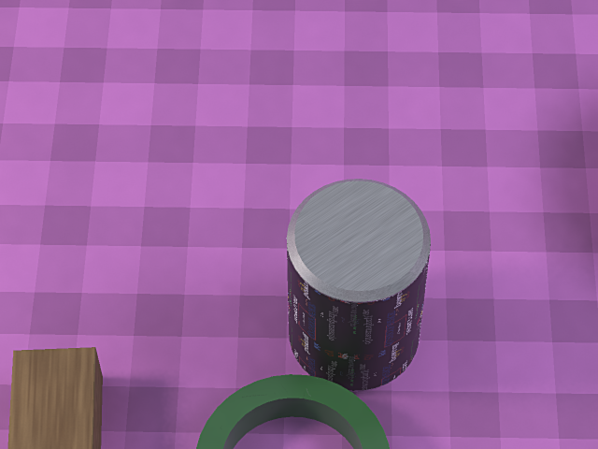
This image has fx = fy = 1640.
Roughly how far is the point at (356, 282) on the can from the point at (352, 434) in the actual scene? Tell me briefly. About 4 inches.
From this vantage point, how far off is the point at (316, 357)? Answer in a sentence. It's 35.1 inches away.
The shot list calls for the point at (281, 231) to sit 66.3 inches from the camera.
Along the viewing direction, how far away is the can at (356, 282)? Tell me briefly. About 32.5 inches from the camera.
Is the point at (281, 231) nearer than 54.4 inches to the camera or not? yes
